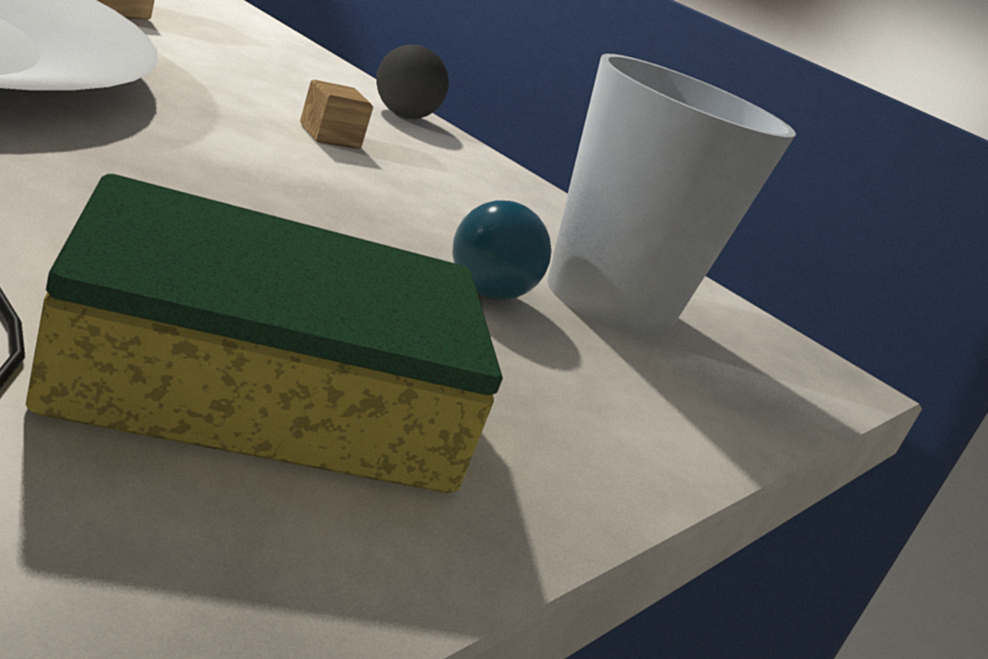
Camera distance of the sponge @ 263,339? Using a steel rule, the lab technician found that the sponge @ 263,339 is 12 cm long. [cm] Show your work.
Real size = 12.0 cm (from the question)
Edges: (46, 288), (502, 375)
Apparent size = sqrt((502 - 46)**2 + (375 - 288)**2) = 464 px
Focal length ~ 1040 px
Depth = focal length * real size / apparent size = 1040 * 12.0 / 464 = 26.9 cm
